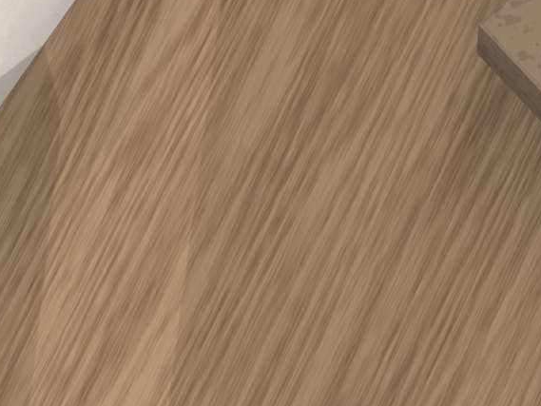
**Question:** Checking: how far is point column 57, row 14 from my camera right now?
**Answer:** The z-distance from the camera to point column 57, row 14 is 485 millimeters.

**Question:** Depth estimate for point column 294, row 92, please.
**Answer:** The z-distance from the camera to point column 294, row 92 is 482 millimeters.

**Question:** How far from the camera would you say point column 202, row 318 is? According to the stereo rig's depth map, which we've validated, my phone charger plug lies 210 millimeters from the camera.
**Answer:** The distance from the camera to point column 202, row 318 is 477 millimeters.

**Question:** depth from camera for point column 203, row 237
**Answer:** The camera sees point column 203, row 237 at a depth of 479 millimeters.

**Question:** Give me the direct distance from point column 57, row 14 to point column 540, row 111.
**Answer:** As the crow flies, point column 57, row 14 to point column 540, row 111 is 122 millimeters.

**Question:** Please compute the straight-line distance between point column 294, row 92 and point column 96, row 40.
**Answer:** Straight-line distance, point column 294, row 92 to point column 96, row 40: 51 millimeters.

